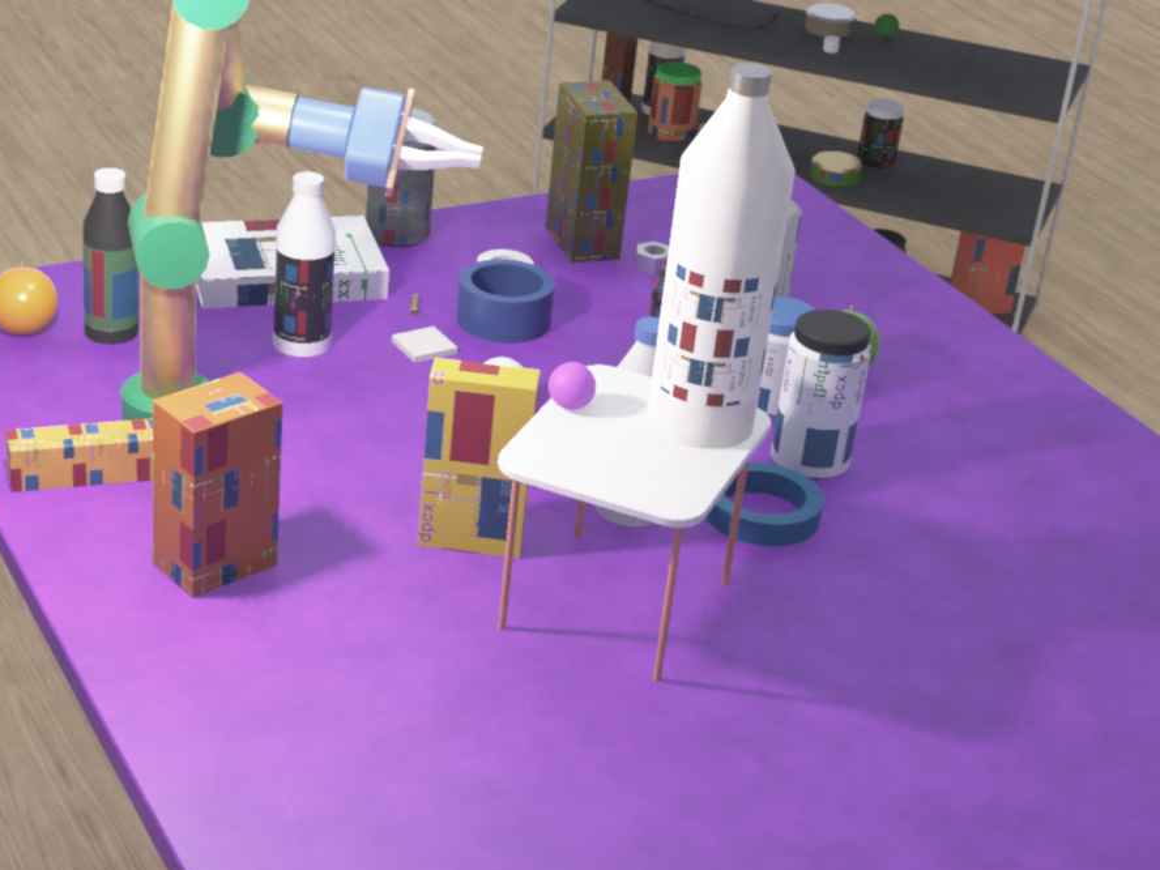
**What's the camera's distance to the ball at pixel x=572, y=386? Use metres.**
1.88m.

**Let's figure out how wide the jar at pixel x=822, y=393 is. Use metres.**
0.07m.

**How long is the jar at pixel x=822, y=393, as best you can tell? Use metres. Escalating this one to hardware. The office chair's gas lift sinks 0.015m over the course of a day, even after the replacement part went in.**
0.16m.

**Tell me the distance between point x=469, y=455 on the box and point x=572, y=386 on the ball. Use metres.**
0.13m.

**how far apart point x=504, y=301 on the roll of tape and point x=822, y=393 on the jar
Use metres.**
0.38m.

